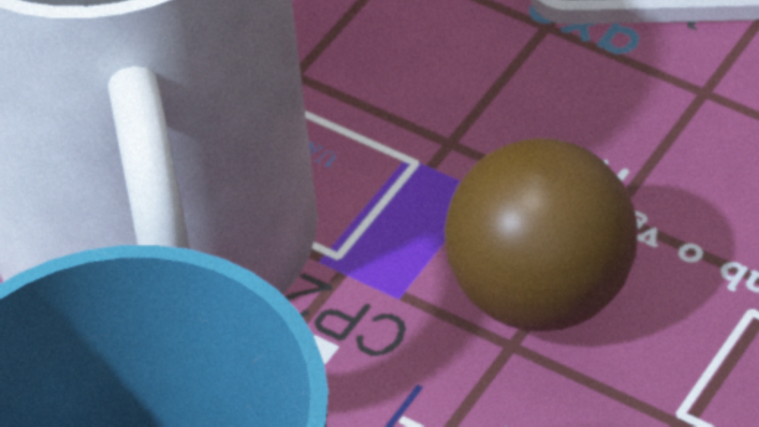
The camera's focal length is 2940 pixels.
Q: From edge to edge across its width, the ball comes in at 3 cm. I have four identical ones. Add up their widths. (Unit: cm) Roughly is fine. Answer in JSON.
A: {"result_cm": 12}
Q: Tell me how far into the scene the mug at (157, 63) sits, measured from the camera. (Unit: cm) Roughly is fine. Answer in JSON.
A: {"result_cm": 42}
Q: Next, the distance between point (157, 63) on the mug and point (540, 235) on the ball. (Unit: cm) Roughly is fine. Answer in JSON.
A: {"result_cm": 7}
